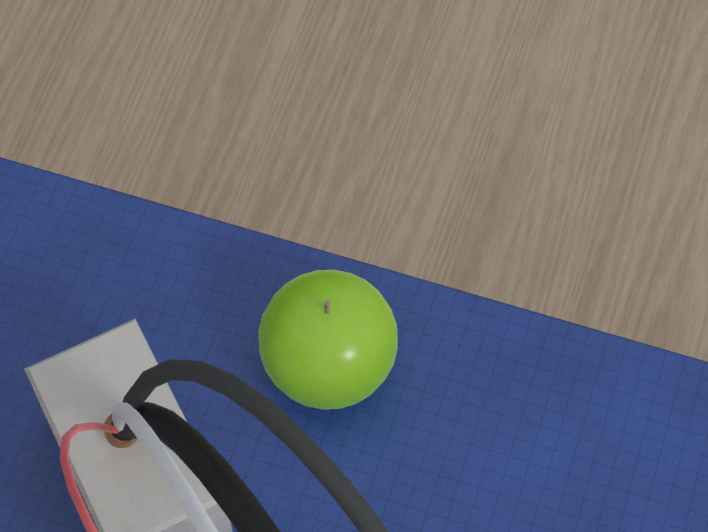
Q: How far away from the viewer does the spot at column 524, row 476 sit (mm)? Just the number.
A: 839
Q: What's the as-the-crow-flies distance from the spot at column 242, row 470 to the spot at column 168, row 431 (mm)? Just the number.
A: 133
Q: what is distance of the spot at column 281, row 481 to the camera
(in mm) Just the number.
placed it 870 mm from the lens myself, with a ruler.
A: 870
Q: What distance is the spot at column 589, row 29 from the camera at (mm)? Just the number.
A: 1893
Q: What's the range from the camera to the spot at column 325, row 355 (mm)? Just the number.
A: 836
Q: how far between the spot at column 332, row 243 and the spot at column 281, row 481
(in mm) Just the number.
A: 913
